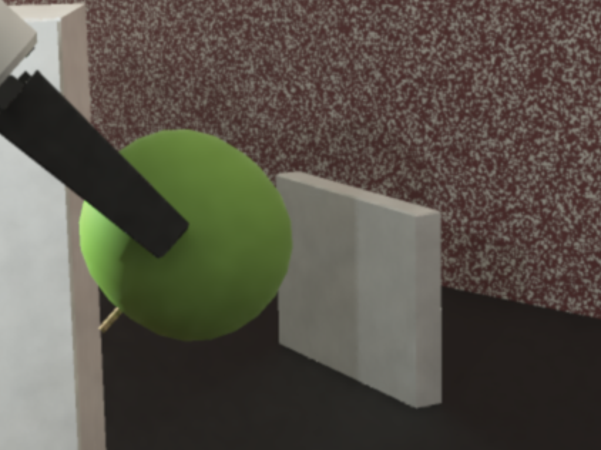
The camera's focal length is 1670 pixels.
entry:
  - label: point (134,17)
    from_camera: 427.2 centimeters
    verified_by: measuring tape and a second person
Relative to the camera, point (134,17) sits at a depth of 427.2 centimeters.
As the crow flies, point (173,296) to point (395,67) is 322.6 centimeters.
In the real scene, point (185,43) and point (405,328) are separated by 153.5 centimeters, point to point.
